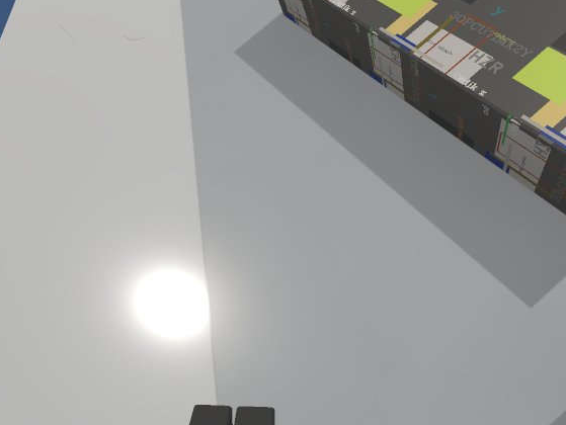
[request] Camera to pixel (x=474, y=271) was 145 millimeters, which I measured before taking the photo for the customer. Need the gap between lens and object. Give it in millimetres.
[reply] 145 millimeters
